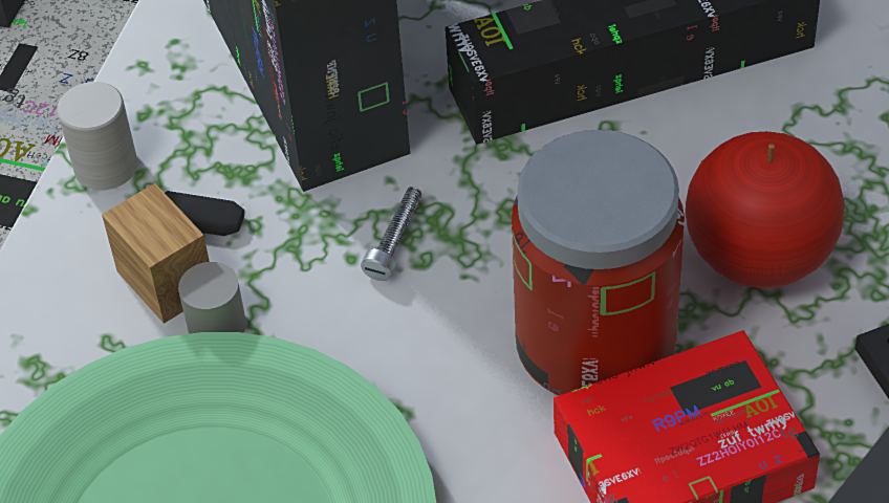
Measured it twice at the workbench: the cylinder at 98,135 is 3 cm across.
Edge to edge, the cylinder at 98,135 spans 3 cm.
